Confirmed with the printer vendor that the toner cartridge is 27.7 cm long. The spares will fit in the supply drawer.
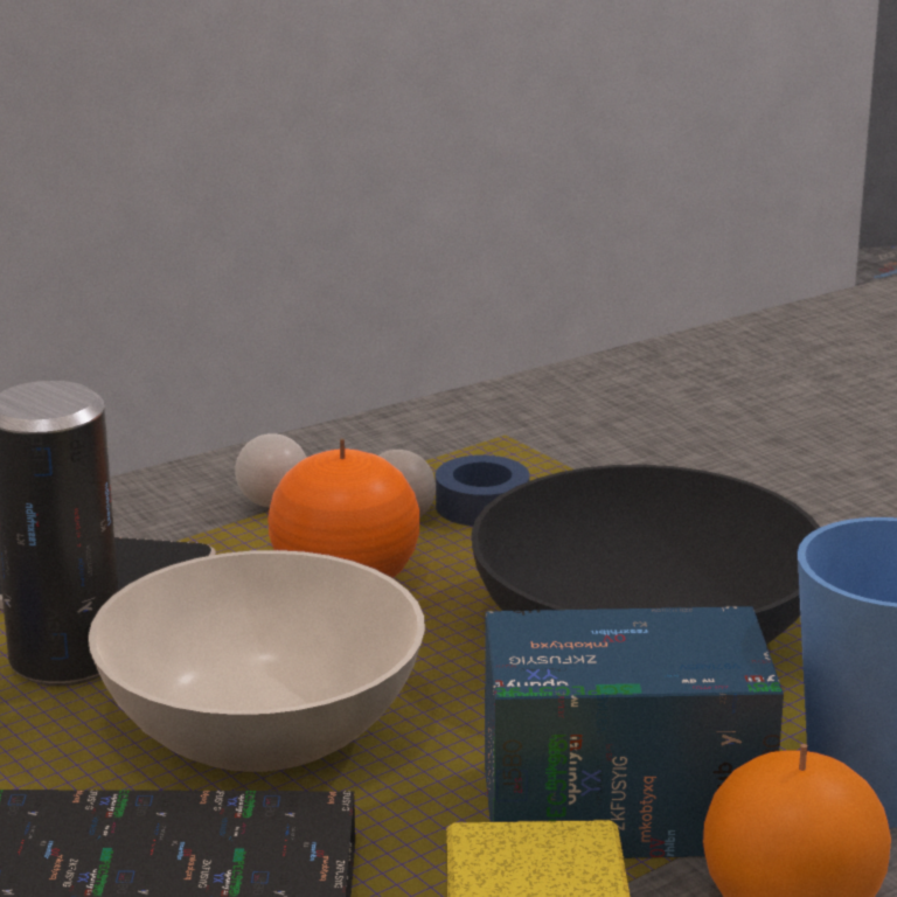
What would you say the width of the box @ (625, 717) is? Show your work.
Depth ≈ 82.0 cm
Opposite edges: (485, 736), (781, 730)
Span in pixels = √((781 - 485)² + (736 - 730)²) = 296 px
Focal length ≈ 2090 px
True span = depth · span in pixels / focal length = 82.0 · 296 / 2090 = 11.6 cm
